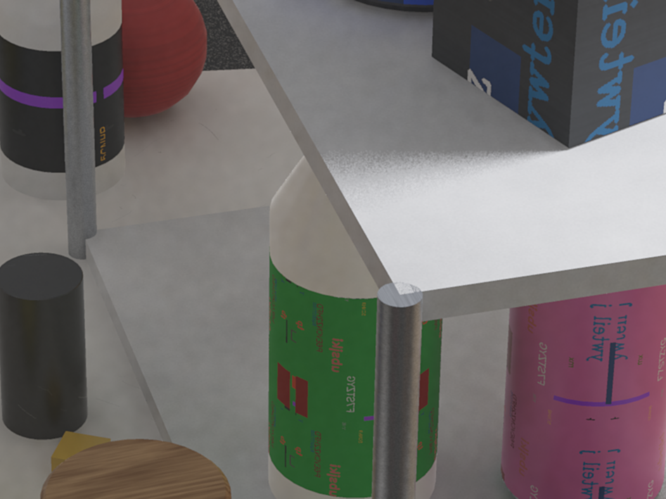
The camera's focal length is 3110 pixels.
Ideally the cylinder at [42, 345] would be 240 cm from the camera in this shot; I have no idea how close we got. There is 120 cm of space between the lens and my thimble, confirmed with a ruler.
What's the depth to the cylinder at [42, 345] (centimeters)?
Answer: about 127.2 cm
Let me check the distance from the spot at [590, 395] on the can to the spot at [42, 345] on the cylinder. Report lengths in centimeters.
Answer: about 23.1 cm
